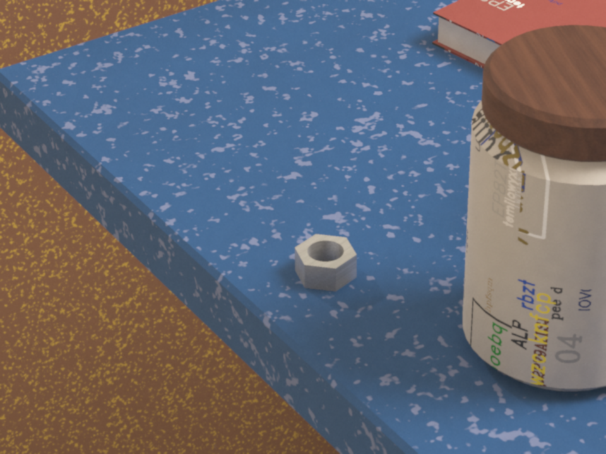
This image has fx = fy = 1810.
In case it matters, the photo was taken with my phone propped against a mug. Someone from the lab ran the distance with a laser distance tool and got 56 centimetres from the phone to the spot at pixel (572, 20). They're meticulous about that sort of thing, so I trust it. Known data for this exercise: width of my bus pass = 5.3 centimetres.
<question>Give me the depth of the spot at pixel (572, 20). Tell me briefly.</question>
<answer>56 centimetres.</answer>
